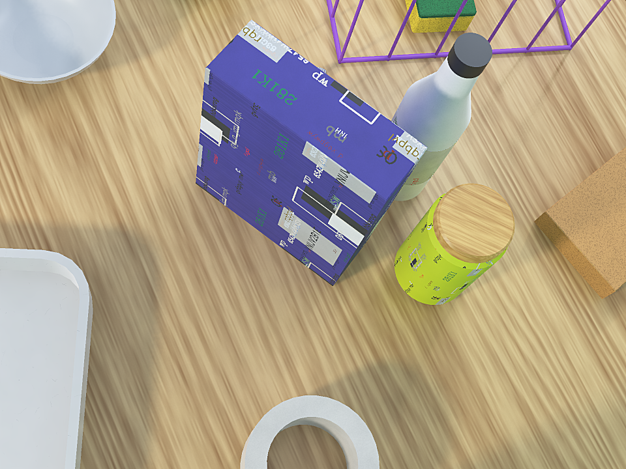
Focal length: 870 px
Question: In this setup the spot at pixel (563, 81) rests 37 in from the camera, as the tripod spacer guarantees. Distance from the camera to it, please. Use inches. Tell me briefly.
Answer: 37 in.

